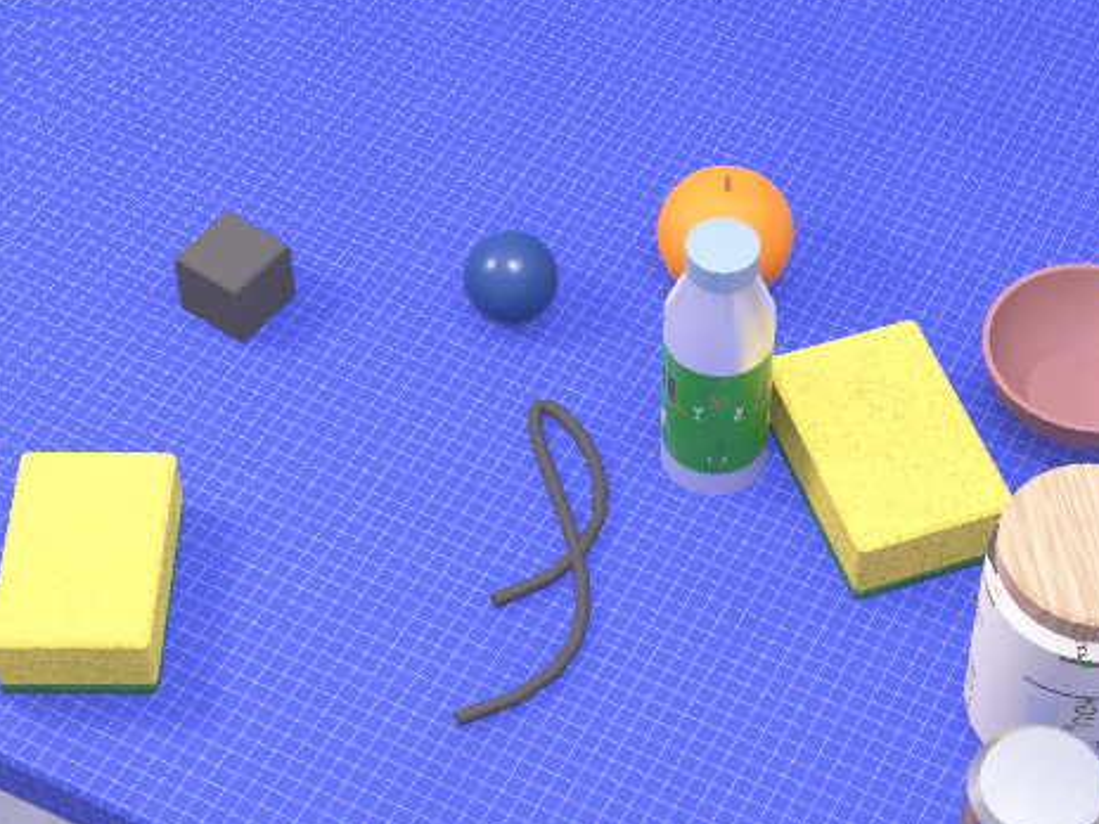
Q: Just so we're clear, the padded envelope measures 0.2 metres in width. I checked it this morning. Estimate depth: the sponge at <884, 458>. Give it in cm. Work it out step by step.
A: True span ≈ 7.9 cm
Endpoints: (803, 497), (966, 417)
Span in the image = √((966 − 803)² + (497 − 417)²) = 182 px
Focal length ≈ 2940 px
Distance = focal length × true span / span in the image = 2940 × 7.9 / 182 = 127.6 cm
